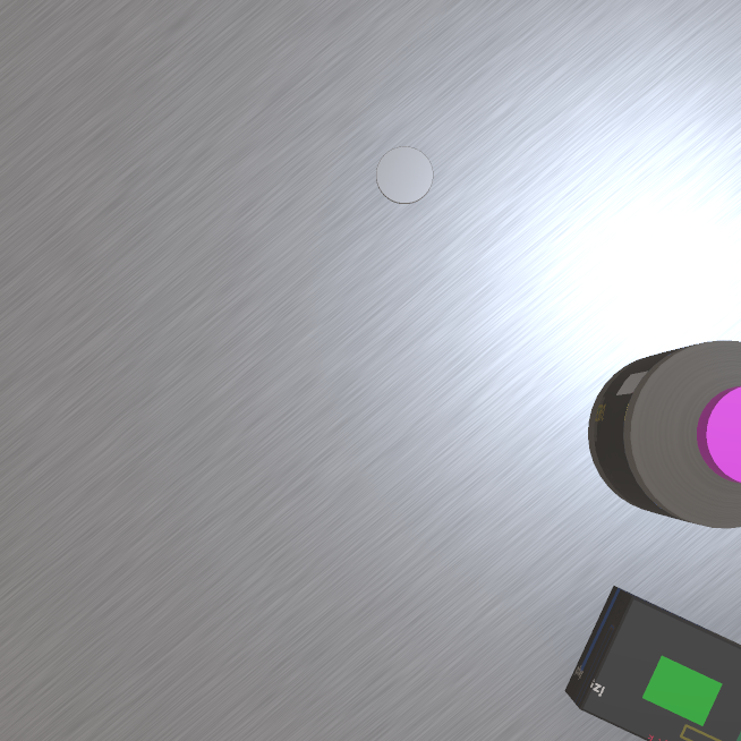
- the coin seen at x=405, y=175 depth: 57.7 cm
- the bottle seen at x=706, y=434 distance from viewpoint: 45.1 cm
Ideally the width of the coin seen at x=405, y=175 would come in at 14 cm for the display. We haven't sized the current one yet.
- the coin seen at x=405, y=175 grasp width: 2.1 cm
